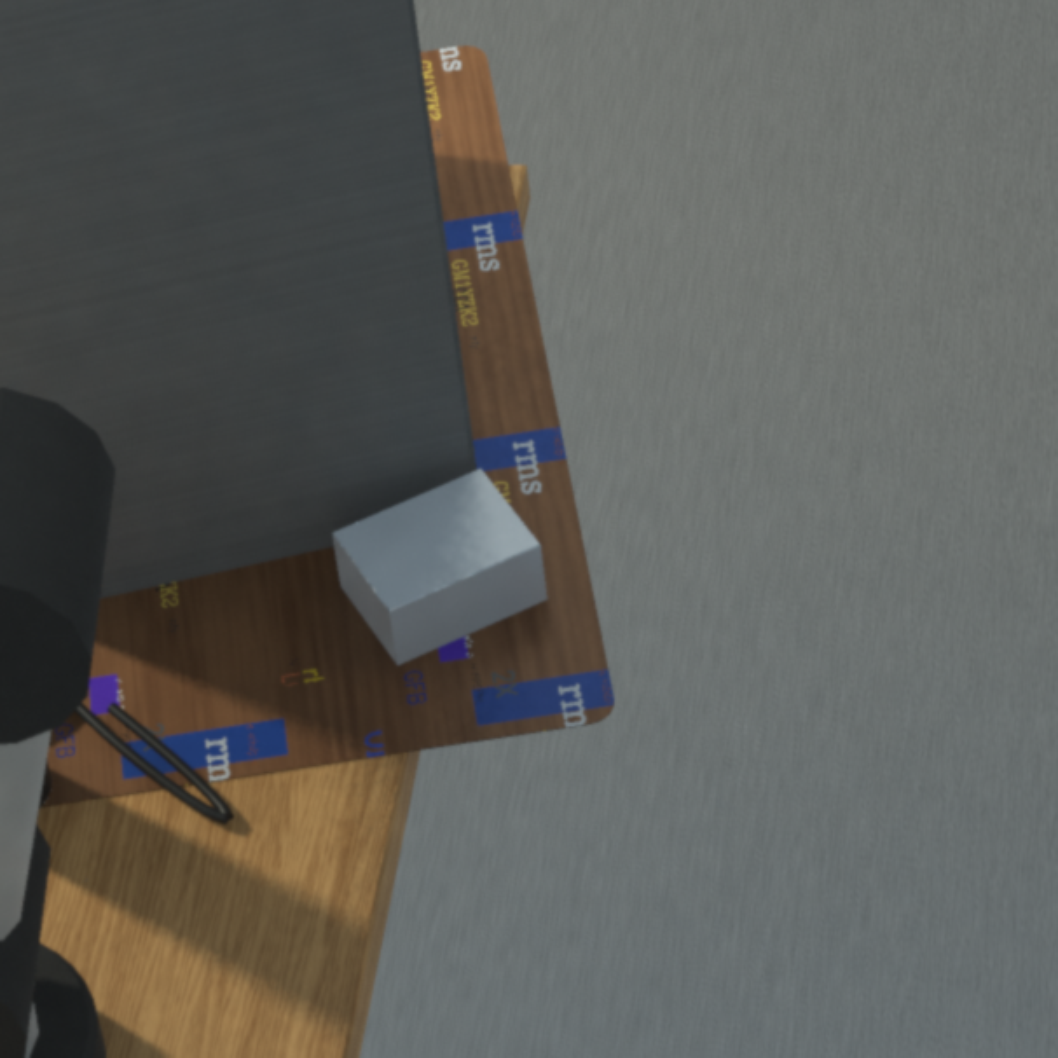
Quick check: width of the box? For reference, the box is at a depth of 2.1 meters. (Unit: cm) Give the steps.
Depth ~ 210.0 cm, as given
Edges: (354, 603), (525, 528)
Span in pixels = sqrt((525 - 354)**2 + (603 - 528)**2) = 187 px
Focal length ~ 4320 px
Actual span = depth * span in pixels / focal length = 210.0 * 187 / 4320 = 9.1 cm
